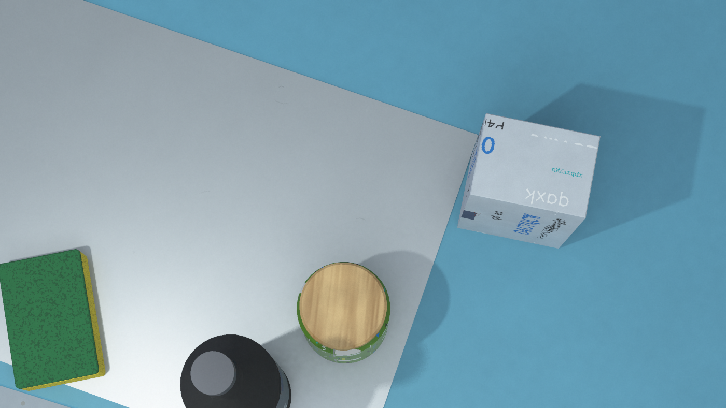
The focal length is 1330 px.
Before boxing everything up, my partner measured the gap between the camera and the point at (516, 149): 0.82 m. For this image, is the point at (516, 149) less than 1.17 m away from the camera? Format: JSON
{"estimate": true}

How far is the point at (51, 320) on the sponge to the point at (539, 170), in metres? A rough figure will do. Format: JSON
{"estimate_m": 0.34}

